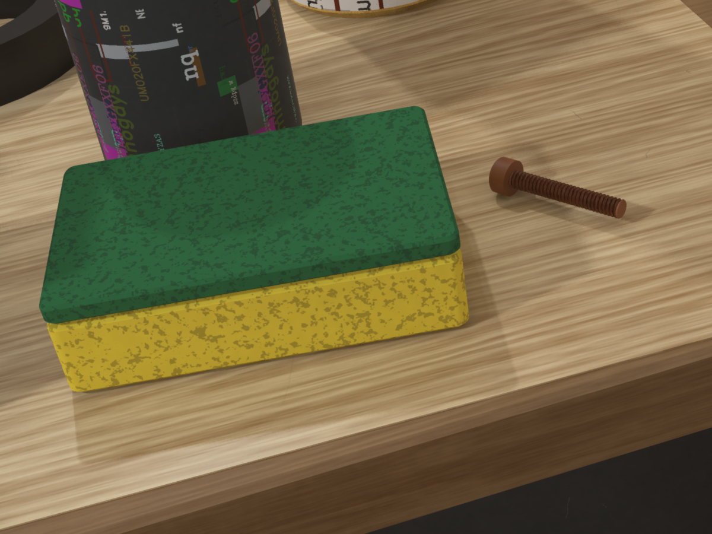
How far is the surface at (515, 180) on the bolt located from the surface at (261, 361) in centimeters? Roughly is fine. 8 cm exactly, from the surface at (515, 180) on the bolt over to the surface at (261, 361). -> 8
